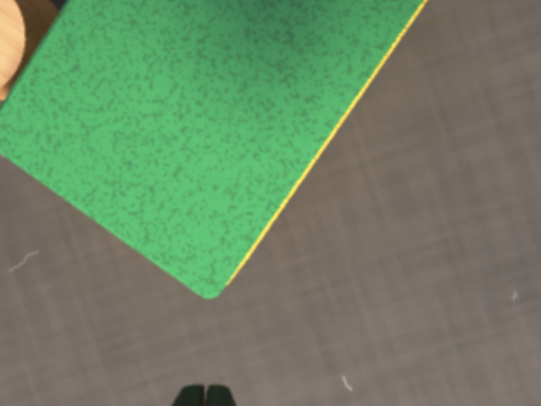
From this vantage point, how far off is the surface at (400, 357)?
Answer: ~21.5 cm.
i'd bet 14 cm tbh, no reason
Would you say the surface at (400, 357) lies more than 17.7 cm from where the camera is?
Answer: Yes.
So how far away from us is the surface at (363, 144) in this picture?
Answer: ~21 cm.
